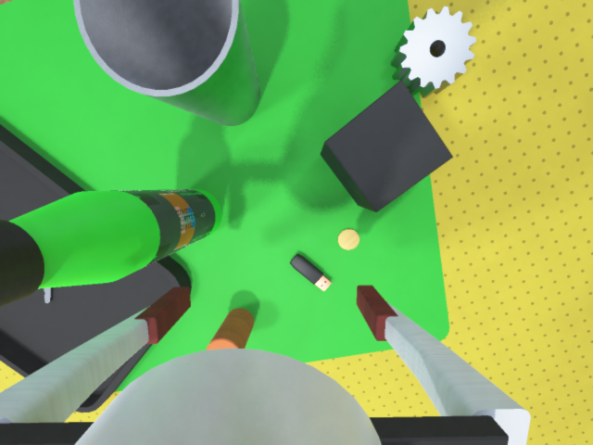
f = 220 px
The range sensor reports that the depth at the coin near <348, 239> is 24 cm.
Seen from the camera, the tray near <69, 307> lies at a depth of 27 cm.
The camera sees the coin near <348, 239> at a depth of 24 cm.
